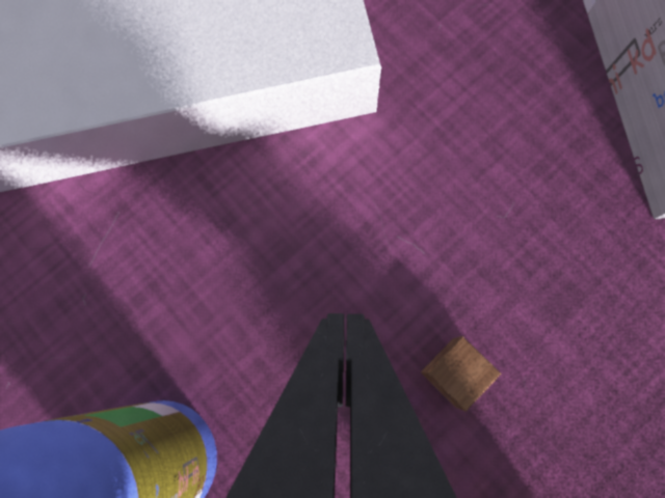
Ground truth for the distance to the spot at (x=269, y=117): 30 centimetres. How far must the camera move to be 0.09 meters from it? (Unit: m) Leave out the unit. 0.21
